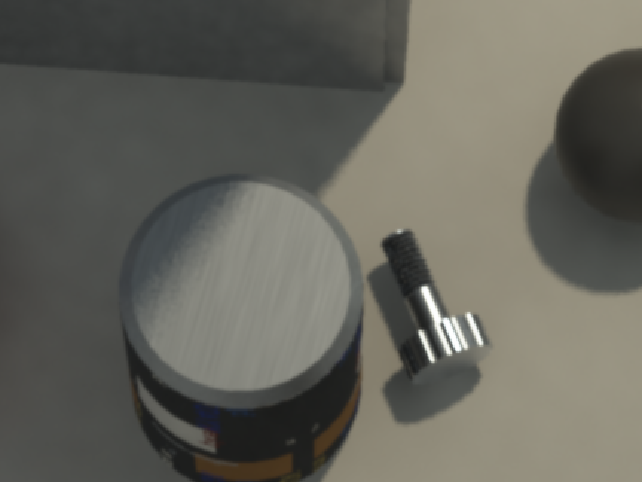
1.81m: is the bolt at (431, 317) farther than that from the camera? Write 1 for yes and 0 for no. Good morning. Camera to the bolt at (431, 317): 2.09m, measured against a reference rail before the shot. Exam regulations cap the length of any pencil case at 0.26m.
1
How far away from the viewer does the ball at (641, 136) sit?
2.06m
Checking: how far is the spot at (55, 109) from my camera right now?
2.15m
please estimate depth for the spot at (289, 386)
1.95m
